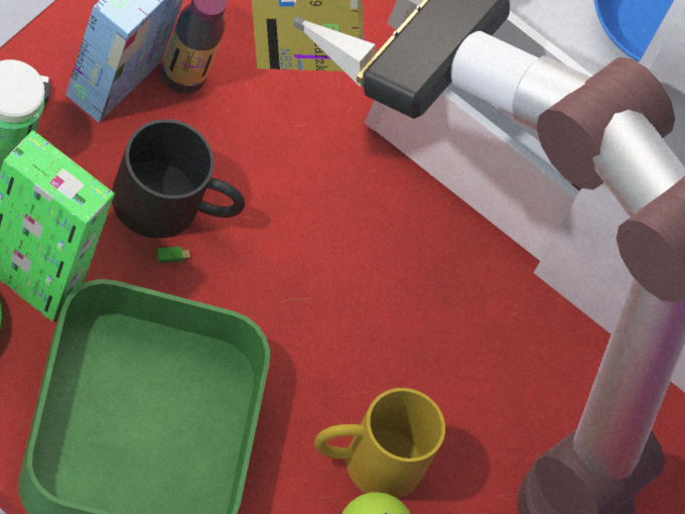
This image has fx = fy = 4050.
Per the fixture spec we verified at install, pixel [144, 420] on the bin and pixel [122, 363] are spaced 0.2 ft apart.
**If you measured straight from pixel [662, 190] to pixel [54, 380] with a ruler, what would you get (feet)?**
The segment joining pixel [662, 190] and pixel [54, 380] has a length of 2.2 ft.

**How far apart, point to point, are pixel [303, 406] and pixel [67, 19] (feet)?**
The Euclidean distance from pixel [303, 406] to pixel [67, 19] measures 1.5 ft.

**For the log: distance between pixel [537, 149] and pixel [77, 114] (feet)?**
Going straight from pixel [537, 149] to pixel [77, 114] covers 1.5 ft.

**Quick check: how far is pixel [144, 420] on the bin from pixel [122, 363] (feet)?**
The Euclidean distance from pixel [144, 420] on the bin to pixel [122, 363] measures 0.2 ft.

